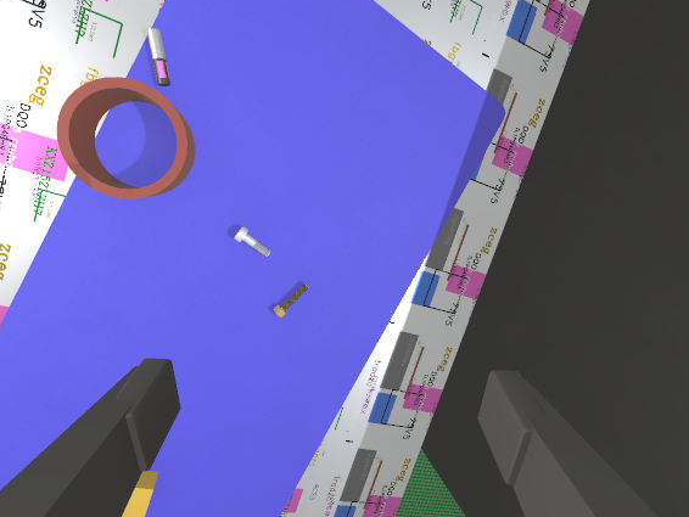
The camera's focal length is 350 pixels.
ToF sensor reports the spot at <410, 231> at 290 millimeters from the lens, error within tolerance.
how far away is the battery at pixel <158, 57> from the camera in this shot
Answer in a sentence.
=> Measured from the camera, the battery at pixel <158, 57> is 210 millimeters away.
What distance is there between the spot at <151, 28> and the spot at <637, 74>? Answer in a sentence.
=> Measured point to point, the spot at <151, 28> and the spot at <637, 74> are 510 millimeters apart.
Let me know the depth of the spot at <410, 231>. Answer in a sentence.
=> Seen from the camera, the spot at <410, 231> lies at a depth of 290 millimeters.
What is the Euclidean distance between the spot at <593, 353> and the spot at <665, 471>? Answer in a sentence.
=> Taking depth into account, the spot at <593, 353> and the spot at <665, 471> are 108 millimeters apart.
